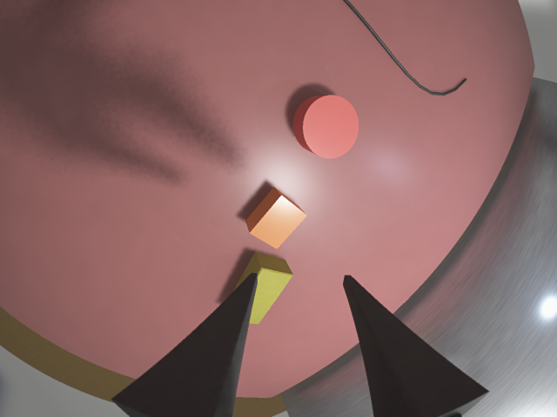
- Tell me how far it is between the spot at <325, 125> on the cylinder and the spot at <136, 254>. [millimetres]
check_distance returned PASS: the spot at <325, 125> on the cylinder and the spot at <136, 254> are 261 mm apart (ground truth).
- 261 mm
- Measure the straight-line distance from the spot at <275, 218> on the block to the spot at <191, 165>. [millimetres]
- 103 mm
